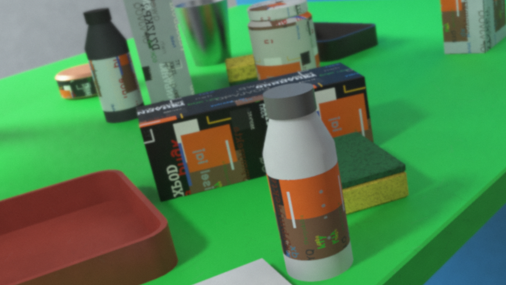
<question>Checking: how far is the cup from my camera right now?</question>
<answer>1044 mm.</answer>
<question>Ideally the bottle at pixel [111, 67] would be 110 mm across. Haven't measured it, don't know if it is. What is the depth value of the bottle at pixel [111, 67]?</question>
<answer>822 mm.</answer>
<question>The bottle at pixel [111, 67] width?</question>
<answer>49 mm.</answer>
